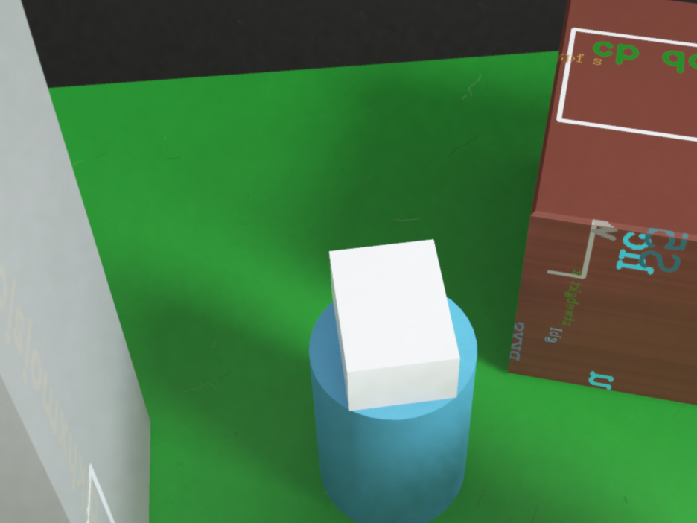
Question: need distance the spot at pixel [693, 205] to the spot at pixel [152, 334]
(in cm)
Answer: 12.6 centimetres.

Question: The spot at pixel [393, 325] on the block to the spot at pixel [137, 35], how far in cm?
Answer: 37.6 centimetres.

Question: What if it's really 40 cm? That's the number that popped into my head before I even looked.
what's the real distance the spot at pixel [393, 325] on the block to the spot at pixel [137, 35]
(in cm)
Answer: 37.6 centimetres.

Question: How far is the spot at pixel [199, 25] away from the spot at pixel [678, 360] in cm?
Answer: 35.4 centimetres.

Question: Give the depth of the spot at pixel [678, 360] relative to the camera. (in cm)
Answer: 24.4 centimetres.

